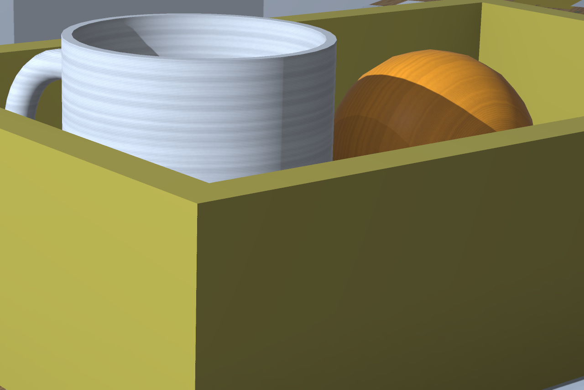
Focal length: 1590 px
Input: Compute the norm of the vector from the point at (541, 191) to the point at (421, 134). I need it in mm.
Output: about 87 millimeters
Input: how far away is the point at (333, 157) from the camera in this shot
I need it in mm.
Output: about 542 millimeters
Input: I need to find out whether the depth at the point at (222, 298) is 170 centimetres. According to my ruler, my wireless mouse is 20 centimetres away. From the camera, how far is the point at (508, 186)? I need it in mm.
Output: about 429 millimeters
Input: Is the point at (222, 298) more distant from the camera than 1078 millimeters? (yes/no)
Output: no
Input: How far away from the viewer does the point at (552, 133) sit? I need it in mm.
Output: about 441 millimeters
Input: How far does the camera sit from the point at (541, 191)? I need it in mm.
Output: about 439 millimeters
